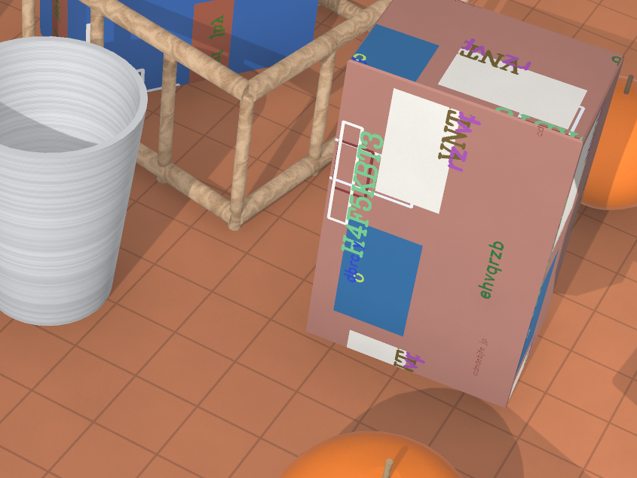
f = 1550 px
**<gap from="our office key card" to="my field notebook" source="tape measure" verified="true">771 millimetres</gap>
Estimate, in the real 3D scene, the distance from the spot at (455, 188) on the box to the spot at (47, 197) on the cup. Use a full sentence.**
Taking depth into account, the spot at (455, 188) on the box and the spot at (47, 197) on the cup are 160 millimetres apart.

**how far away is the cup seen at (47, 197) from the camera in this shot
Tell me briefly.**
The depth of the cup seen at (47, 197) is 612 millimetres.

